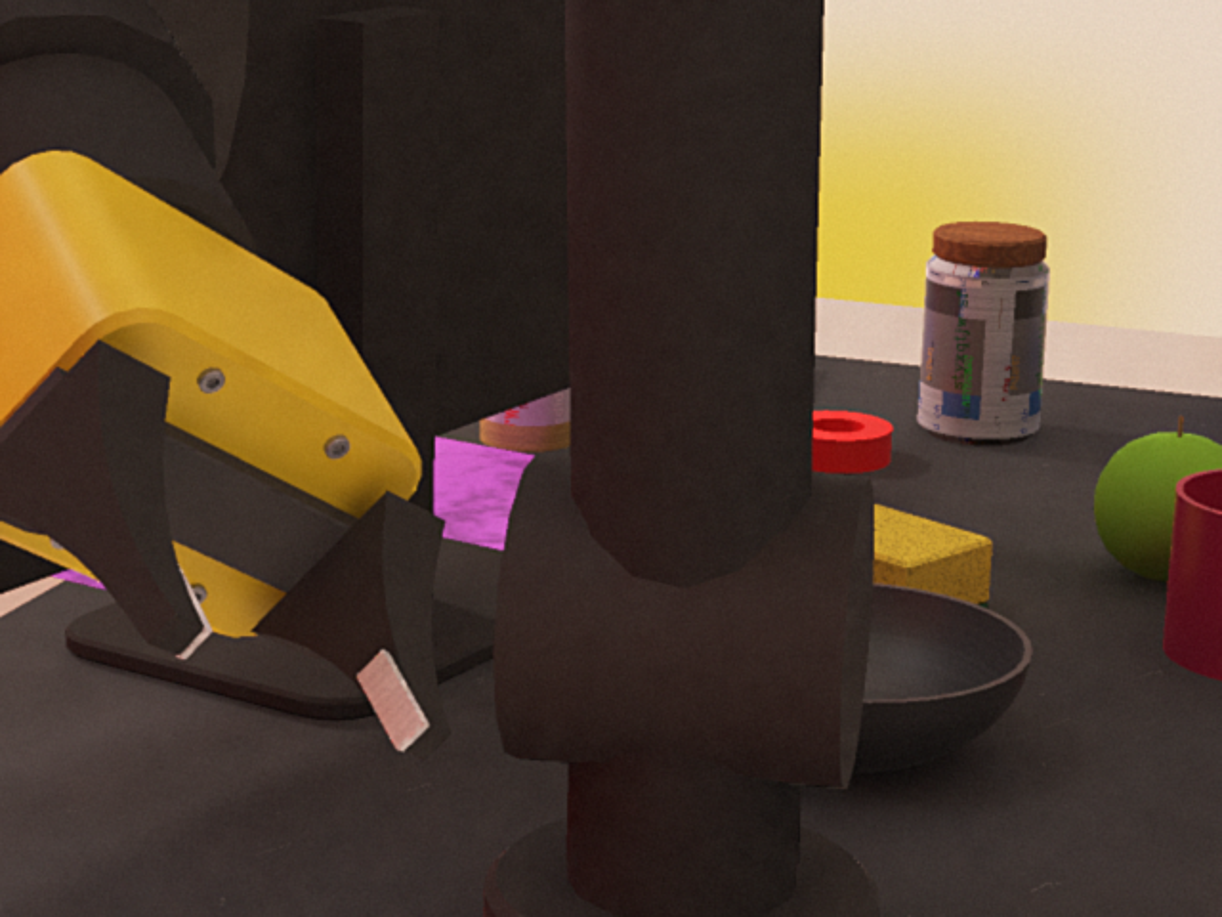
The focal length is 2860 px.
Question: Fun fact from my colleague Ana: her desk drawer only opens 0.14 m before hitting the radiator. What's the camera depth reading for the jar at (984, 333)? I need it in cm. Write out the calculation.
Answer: True span ≈ 7.0 cm
Edges: (922, 329), (1046, 337)
Apparent span = √((1046 - 922)² + (337 - 329)²) = 124 px
Distance = focal length · true span / apparent span = 2860 · 7.0 / 124 = 161.5 cm
